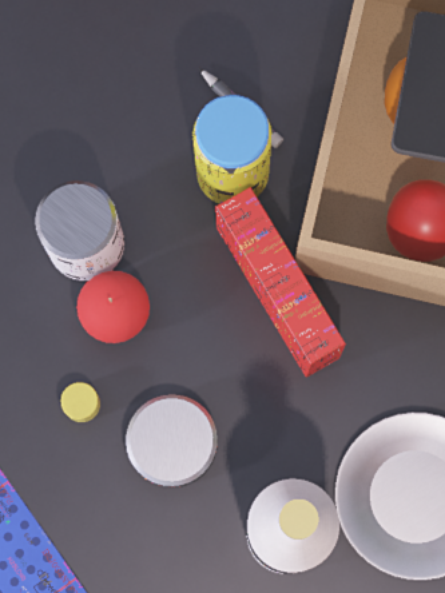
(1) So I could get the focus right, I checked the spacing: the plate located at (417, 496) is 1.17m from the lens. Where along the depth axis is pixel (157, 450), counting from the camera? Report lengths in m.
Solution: 1.15m.
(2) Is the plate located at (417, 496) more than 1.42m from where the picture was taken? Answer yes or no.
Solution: No.
